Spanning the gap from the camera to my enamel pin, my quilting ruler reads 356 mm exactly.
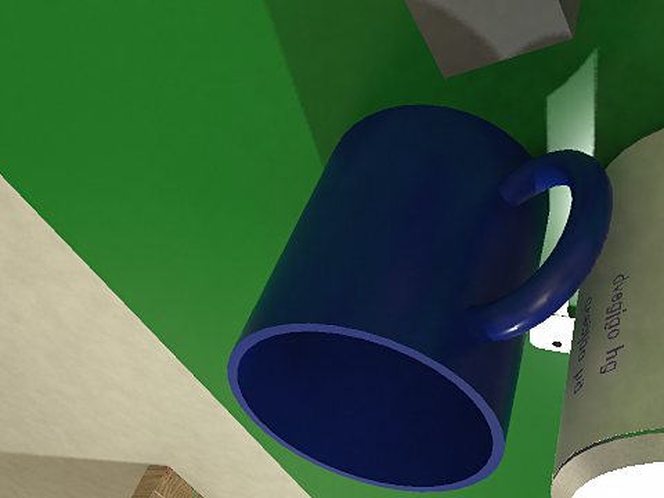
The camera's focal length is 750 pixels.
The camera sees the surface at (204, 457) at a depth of 2166 mm.
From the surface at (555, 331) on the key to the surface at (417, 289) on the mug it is 124 mm.
